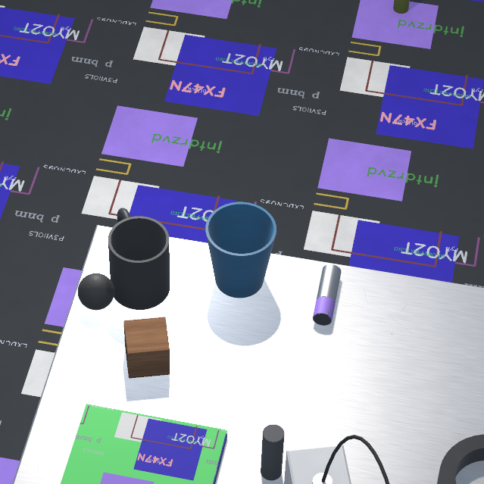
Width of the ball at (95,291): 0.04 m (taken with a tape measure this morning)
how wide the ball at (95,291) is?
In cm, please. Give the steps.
Real size = 4.0 cm (from the question)
No estimate is needed, so the answer is 4.0 cm.
